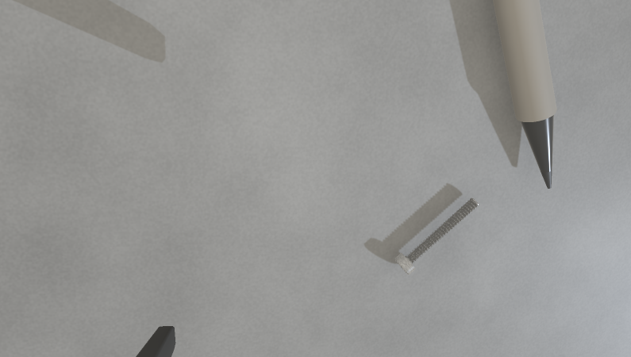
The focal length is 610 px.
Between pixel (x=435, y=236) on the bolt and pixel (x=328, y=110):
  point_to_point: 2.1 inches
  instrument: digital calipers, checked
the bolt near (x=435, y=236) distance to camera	7.5 inches.
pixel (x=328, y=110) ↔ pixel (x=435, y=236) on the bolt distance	2.1 inches.
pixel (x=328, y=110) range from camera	6.7 inches.
